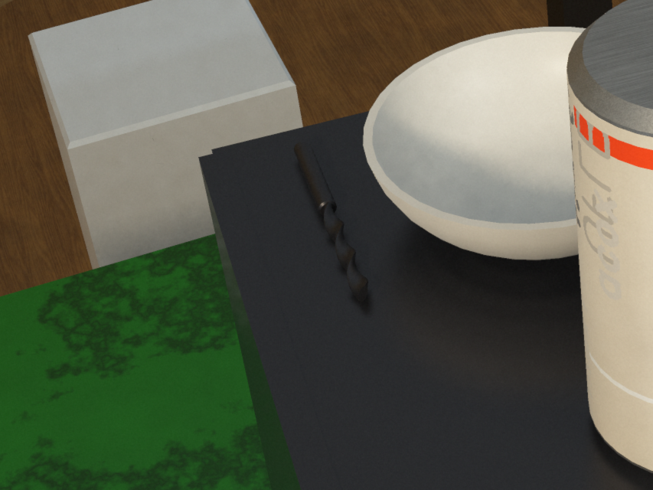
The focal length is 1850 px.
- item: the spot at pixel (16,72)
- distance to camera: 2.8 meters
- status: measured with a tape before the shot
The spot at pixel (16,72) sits 2.8 meters from the camera.
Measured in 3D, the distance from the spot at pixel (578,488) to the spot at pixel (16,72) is 2.4 meters.
